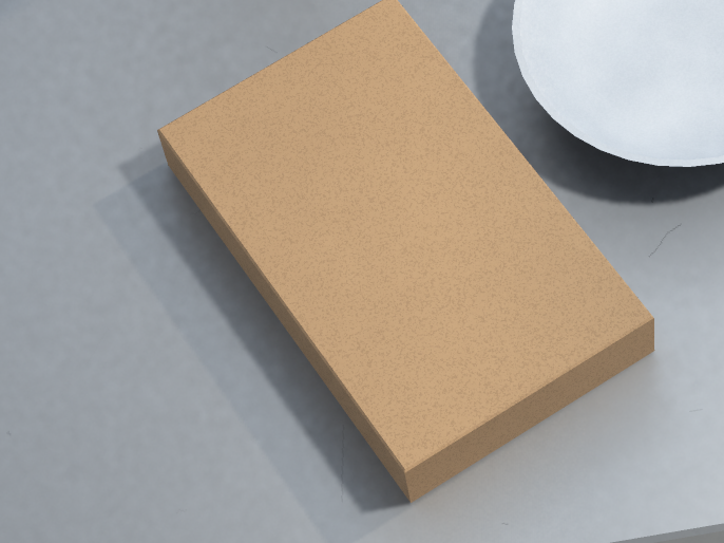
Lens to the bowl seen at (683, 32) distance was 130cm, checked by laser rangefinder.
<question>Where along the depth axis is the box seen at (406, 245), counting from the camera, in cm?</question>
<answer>122.3cm.</answer>
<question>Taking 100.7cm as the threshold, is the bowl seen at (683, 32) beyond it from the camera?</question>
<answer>Yes.</answer>
